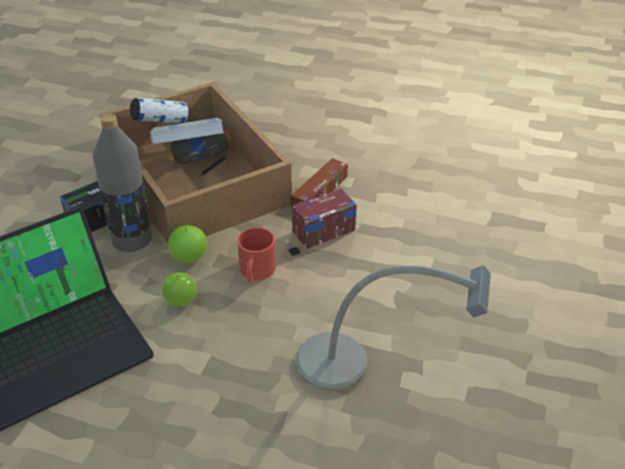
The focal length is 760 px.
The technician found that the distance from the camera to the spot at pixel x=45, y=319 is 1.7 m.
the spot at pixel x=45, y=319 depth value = 1.7 m.
